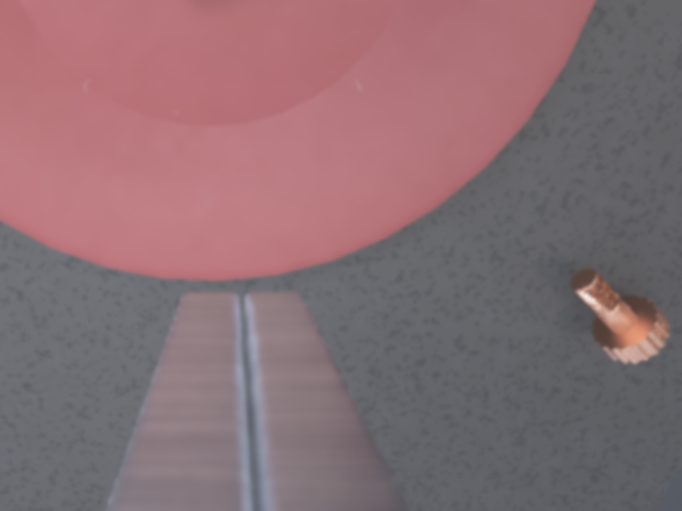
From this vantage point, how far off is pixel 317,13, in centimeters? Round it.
18
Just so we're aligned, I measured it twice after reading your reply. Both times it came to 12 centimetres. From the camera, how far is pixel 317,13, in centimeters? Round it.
12
